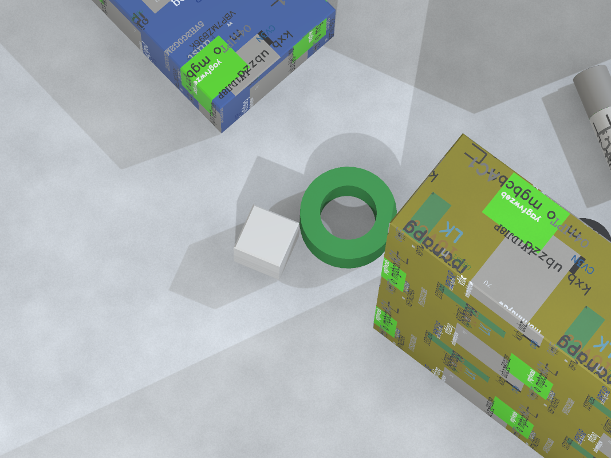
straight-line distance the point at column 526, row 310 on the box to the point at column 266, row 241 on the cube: 0.227 m.
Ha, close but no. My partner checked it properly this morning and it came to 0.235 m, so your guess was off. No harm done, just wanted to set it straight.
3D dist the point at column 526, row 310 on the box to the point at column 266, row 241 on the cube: 0.235 m.
